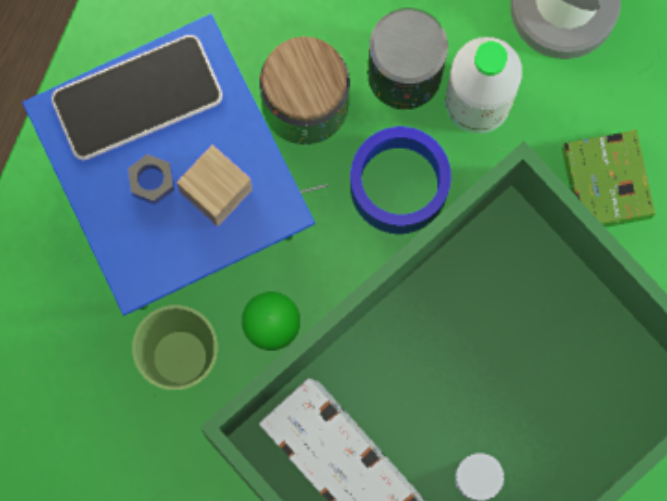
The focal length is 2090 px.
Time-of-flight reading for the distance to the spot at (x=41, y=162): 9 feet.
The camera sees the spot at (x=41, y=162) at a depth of 9 feet.
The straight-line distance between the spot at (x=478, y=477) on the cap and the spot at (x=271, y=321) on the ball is 1 foot.
